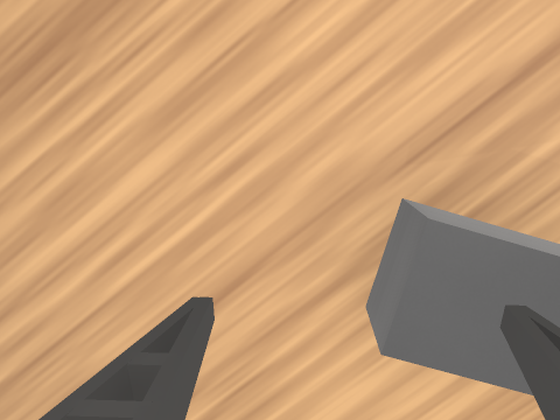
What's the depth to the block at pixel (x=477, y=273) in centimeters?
11.7 centimetres.
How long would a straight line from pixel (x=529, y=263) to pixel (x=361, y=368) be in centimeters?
7.5 centimetres.
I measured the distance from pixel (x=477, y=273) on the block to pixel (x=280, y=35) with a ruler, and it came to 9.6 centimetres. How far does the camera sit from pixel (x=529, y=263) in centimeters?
11.5 centimetres.
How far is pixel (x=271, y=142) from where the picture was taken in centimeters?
14.8 centimetres.
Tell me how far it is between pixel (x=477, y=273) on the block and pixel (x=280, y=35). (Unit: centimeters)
9.6 centimetres.
